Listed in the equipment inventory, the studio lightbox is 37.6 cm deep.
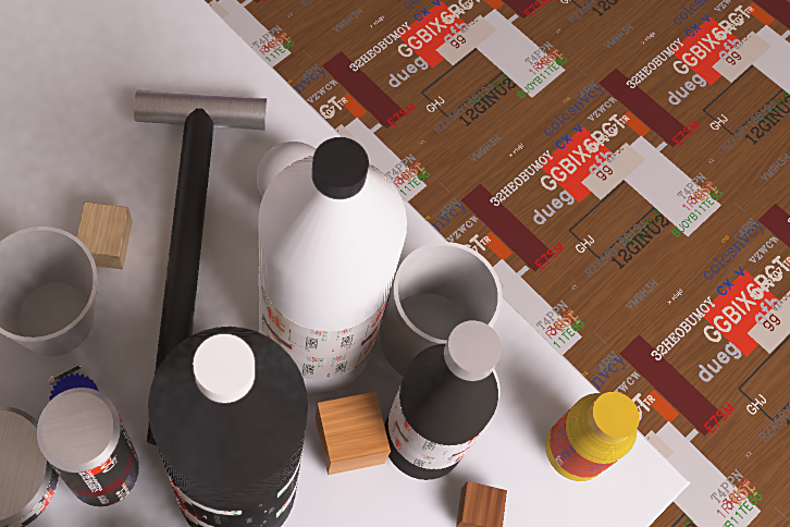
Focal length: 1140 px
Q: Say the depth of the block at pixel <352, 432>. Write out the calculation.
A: True span ≈ 4.5 cm
Edge pixels: (320, 439), (383, 426)
Span in pixels = √((383 − 320)² + (439 − 426)²) = 64 px
Distance = focal length × true span / span in pixels = 1140 × 4.5 / 64 = 80.2 cm
